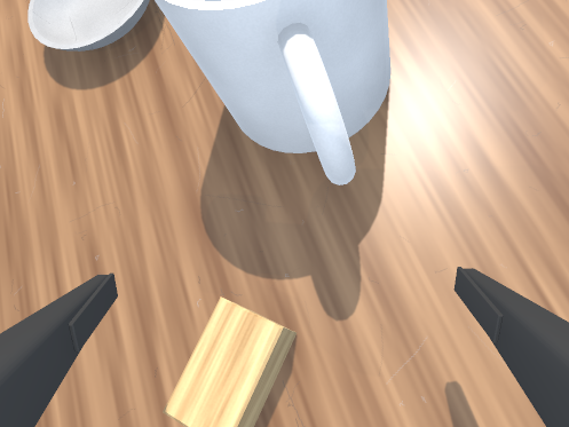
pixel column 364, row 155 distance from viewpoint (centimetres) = 18
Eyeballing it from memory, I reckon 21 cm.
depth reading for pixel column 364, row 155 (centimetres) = 18
